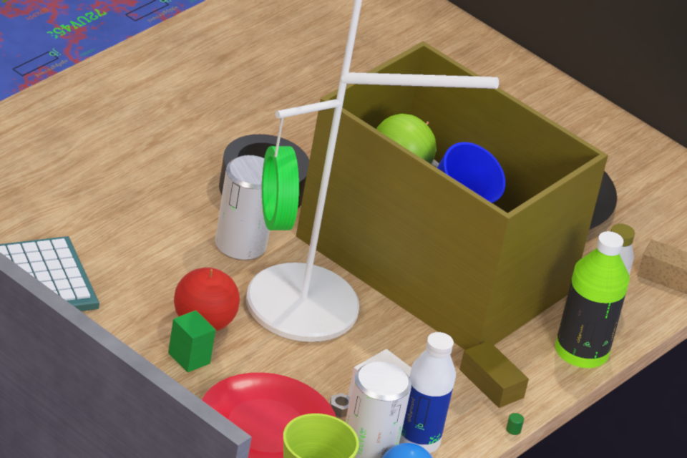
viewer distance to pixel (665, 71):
4.1 meters
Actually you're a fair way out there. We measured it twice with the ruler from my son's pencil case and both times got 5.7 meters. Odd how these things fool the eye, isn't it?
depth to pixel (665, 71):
5.7 meters
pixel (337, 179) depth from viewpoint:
5.2 meters
